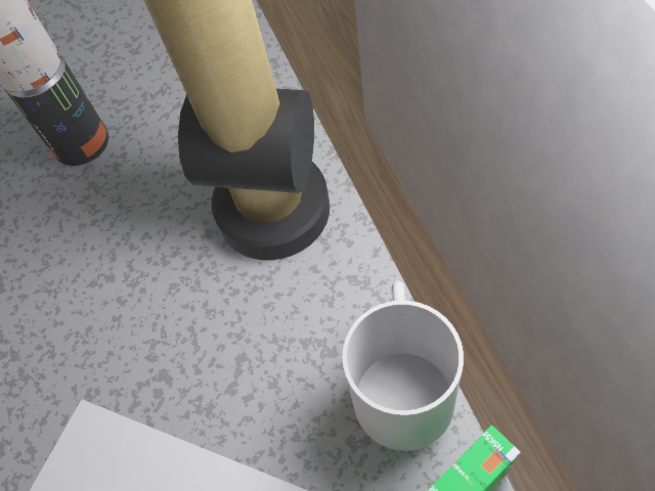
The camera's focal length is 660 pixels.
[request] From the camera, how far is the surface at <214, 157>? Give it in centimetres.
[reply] 55.6 cm
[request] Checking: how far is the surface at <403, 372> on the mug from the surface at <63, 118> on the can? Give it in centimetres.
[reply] 43.3 cm
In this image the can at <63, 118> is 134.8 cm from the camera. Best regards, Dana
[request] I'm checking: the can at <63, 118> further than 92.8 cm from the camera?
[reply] yep
